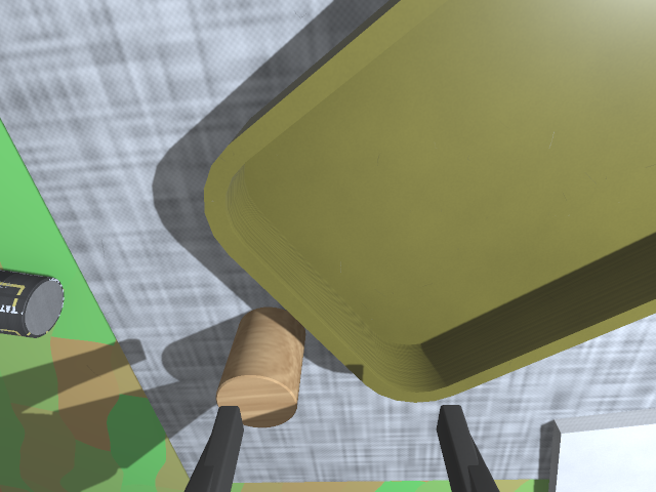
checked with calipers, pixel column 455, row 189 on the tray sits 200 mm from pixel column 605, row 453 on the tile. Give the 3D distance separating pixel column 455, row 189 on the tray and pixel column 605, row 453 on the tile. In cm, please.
20 cm

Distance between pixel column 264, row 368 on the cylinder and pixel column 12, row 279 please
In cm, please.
12.1 cm

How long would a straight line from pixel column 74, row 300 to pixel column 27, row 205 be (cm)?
5.4 cm

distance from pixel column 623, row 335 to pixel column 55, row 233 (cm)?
27.5 cm

